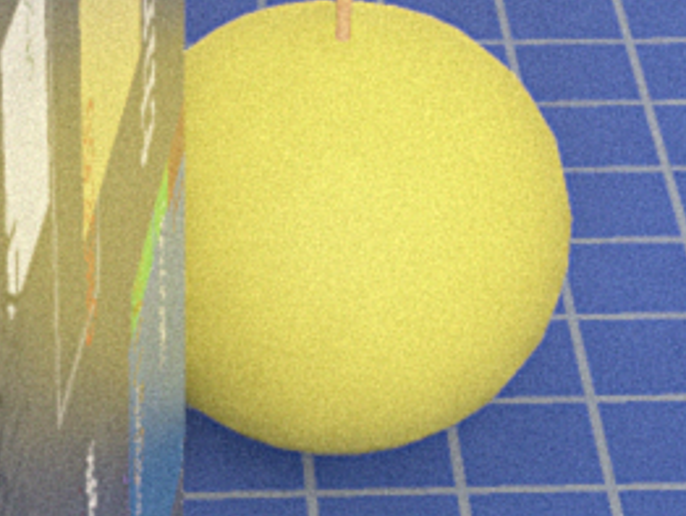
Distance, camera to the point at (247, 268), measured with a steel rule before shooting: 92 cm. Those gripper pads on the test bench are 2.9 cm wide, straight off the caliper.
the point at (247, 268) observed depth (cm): 92
